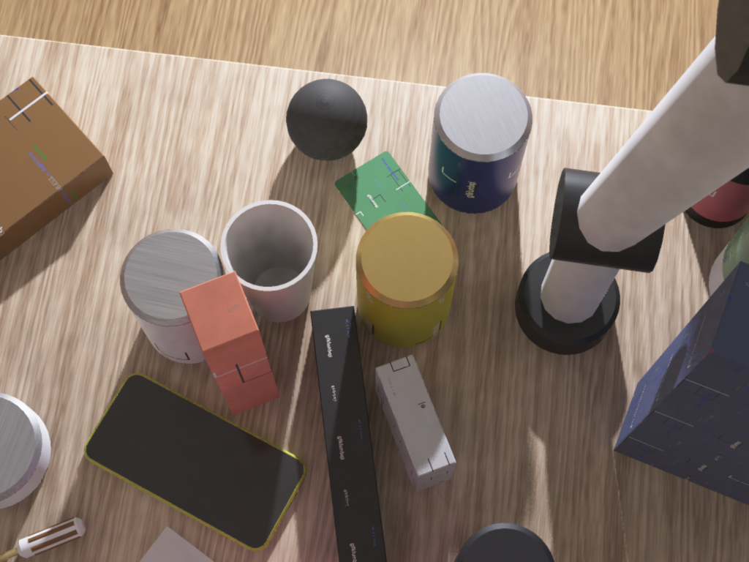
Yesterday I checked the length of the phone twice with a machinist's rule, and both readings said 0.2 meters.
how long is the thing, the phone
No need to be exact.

0.2 meters

